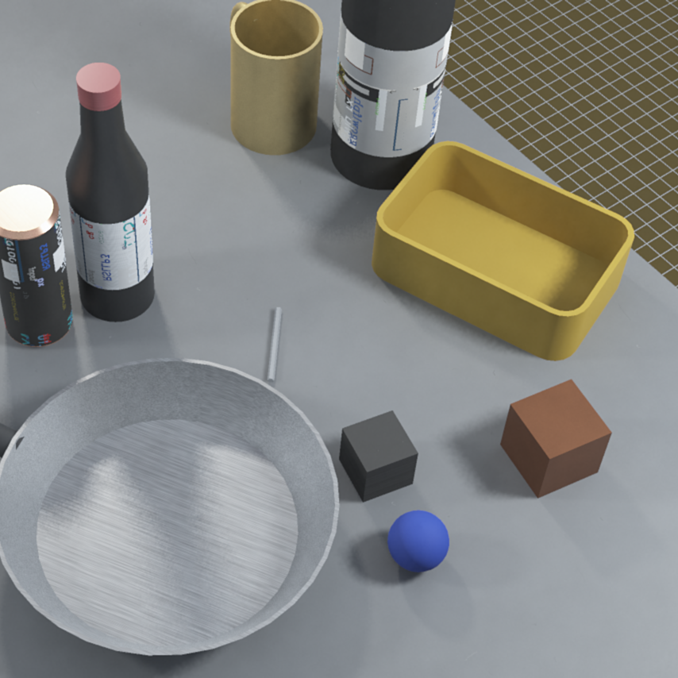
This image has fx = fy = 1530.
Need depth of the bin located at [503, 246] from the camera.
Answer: Depth: 1259 mm.
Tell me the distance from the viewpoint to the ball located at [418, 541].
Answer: Its depth is about 1045 mm.
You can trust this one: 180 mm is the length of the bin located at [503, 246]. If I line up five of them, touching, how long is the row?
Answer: That would be 900 mm.
